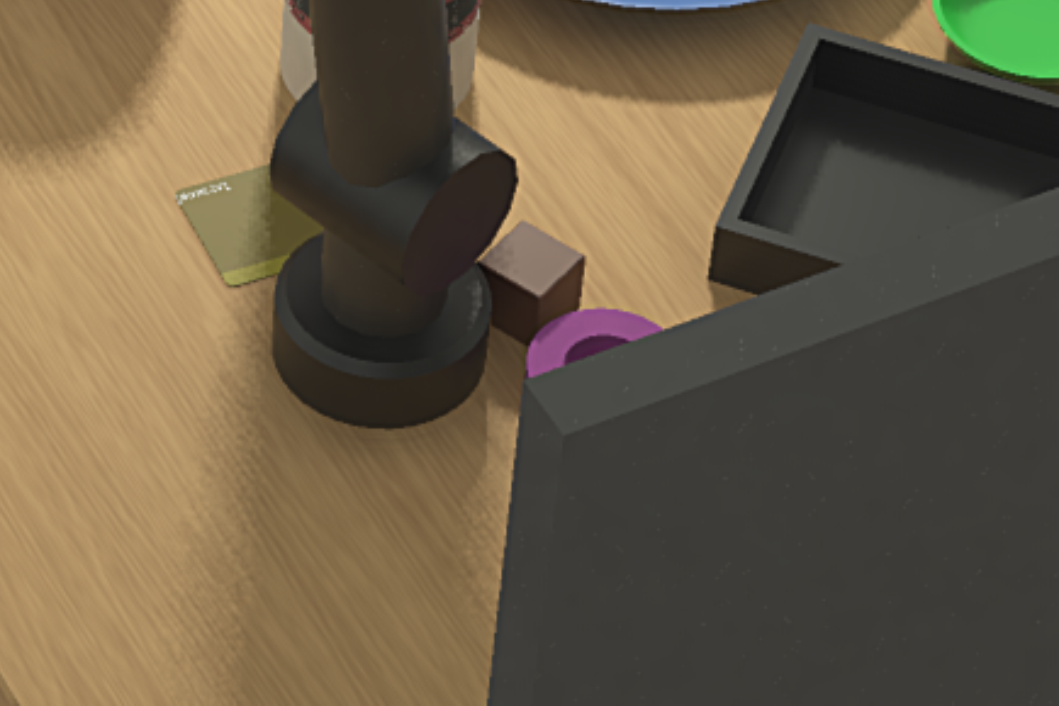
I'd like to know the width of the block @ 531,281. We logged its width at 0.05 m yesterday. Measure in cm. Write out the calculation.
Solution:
Real size ≈ 5.0 cm (your figure)
Answer: 5.0 cm
